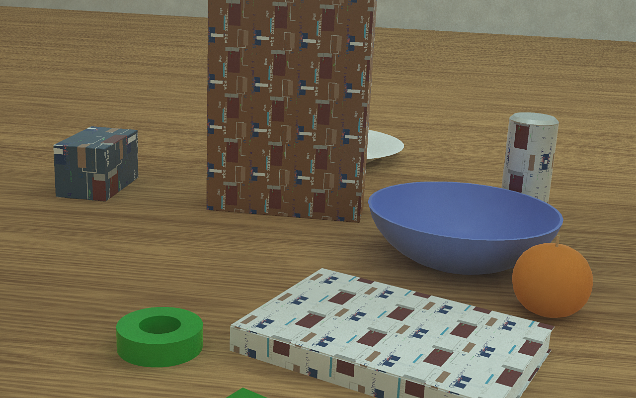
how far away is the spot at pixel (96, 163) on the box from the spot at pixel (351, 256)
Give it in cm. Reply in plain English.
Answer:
Taking depth into account, the spot at pixel (96, 163) on the box and the spot at pixel (351, 256) are 33.4 cm apart.
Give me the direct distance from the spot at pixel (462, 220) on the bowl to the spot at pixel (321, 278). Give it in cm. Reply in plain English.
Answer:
Taking depth into account, the spot at pixel (462, 220) on the bowl and the spot at pixel (321, 278) are 24.8 cm apart.
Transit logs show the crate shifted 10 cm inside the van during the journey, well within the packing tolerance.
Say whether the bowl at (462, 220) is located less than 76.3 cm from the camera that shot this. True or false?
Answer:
False.
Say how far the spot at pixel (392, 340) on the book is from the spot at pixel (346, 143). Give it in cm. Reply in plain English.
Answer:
The direct distance between the spot at pixel (392, 340) on the book and the spot at pixel (346, 143) works out to 35 cm.
